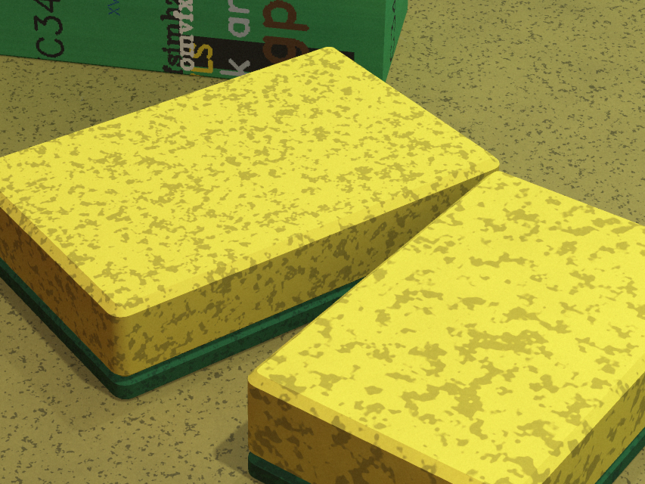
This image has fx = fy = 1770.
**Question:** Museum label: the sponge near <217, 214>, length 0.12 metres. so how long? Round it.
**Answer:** 0.12 metres

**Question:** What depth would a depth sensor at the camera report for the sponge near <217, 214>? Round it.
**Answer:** 0.42 metres

